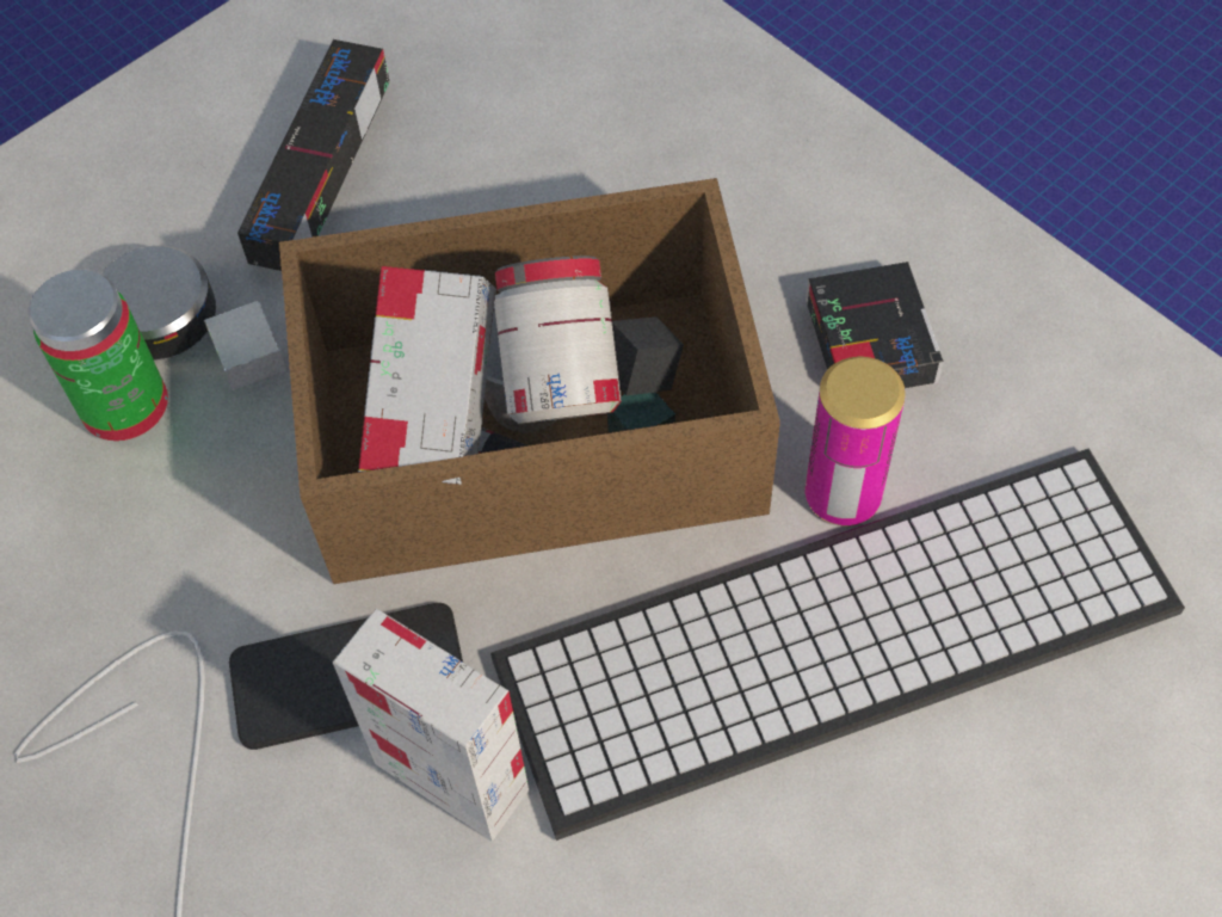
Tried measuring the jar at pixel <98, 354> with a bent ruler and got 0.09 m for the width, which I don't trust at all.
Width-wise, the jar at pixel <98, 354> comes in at 0.06 m.
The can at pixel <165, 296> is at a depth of 1.21 m.
